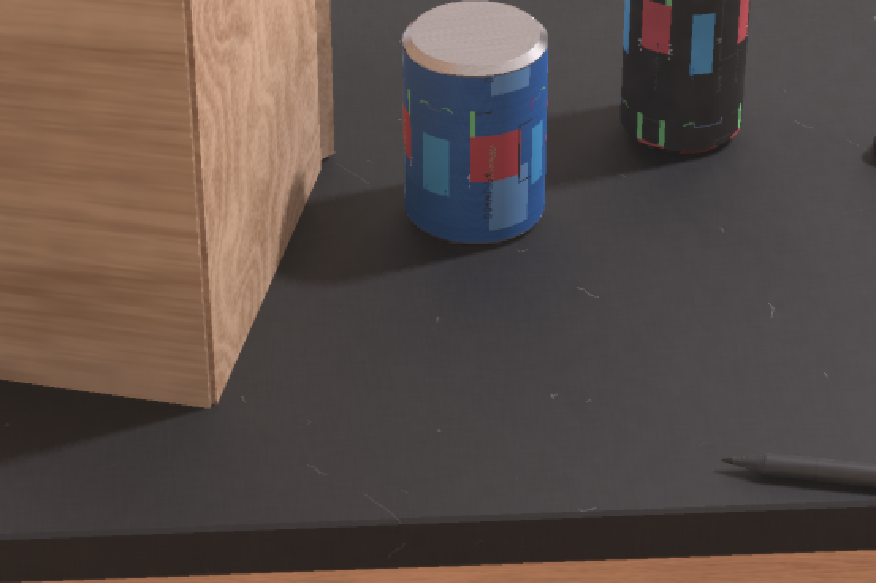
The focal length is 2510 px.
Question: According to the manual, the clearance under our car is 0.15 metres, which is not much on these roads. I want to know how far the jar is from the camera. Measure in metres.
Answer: 1.32 metres

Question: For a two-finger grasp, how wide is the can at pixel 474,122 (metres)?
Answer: 0.07 metres

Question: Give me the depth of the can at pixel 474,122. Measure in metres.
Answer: 1.27 metres

